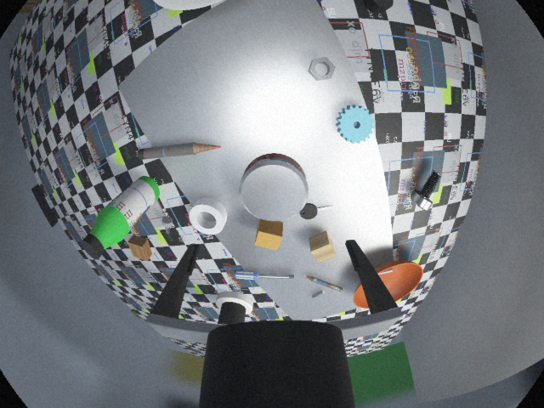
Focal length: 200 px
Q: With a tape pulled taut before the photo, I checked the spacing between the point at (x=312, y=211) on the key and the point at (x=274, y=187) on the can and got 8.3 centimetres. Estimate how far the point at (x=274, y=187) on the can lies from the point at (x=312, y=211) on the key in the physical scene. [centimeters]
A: 8.3 centimetres
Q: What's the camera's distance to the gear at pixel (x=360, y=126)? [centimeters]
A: about 20.7 centimetres
